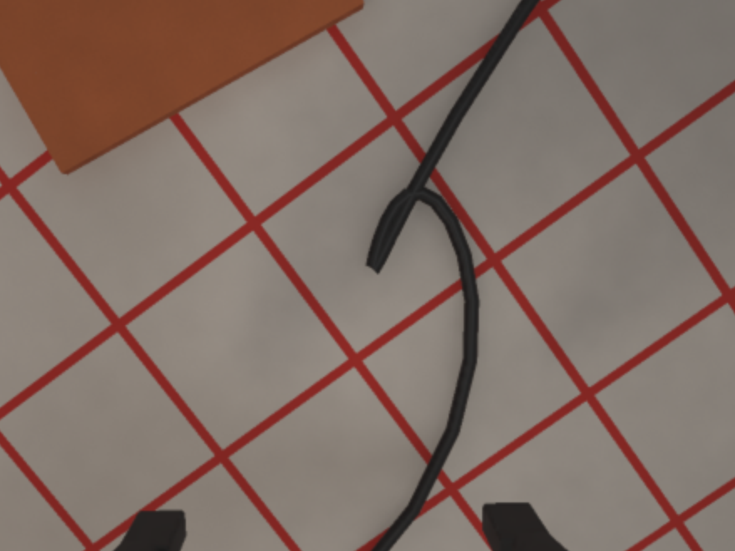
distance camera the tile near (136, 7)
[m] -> 0.189
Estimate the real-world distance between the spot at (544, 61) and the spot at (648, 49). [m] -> 0.03
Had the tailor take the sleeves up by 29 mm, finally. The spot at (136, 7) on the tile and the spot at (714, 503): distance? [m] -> 0.229
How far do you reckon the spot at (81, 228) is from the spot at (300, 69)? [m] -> 0.08
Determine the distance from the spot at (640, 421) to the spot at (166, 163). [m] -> 0.164
